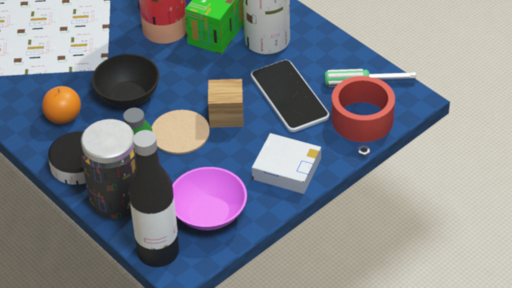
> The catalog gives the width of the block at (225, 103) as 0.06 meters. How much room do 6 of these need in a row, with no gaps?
0.36 meters
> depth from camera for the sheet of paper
about 2.56 meters
